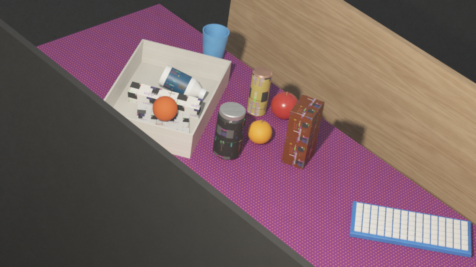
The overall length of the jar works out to 0.15 metres.
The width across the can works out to 0.05 metres.
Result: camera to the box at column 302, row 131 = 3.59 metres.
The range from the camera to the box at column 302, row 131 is 3.59 metres.
